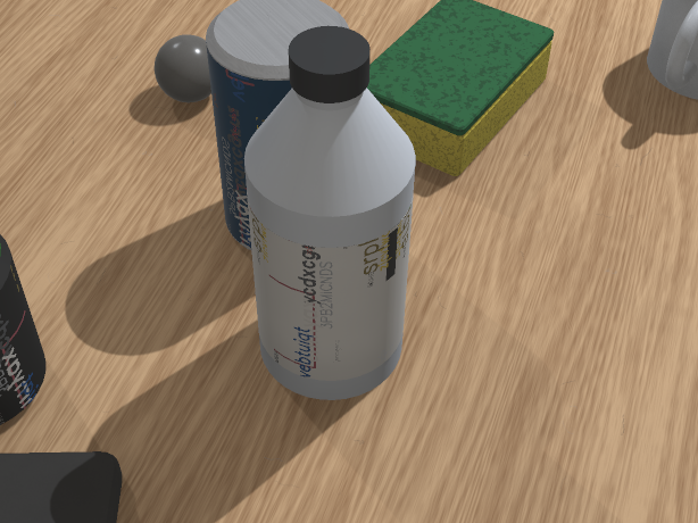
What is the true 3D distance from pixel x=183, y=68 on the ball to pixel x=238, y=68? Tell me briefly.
About 15.3 cm, straight-line.

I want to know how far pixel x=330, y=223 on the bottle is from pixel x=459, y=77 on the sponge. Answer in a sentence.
I'd say 22.3 cm.

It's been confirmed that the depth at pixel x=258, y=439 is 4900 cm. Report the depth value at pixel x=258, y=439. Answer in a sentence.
It looks closer to 46.8 cm, so I'd double-check that 4900 cm.

